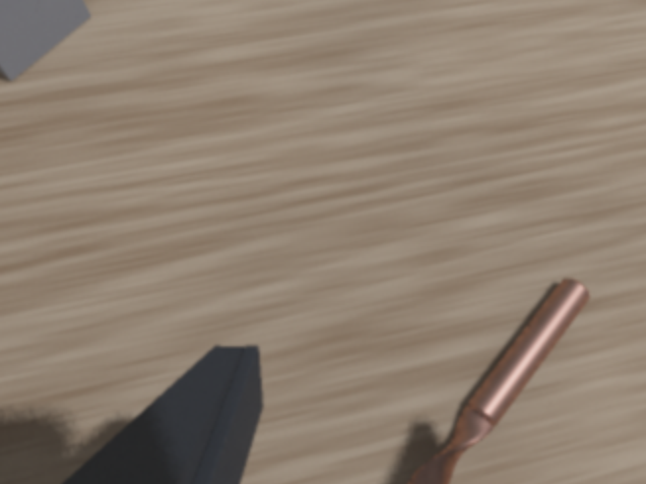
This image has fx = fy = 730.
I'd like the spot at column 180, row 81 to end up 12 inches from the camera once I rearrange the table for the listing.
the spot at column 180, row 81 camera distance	9.5 inches
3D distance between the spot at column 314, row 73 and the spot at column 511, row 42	2.8 inches
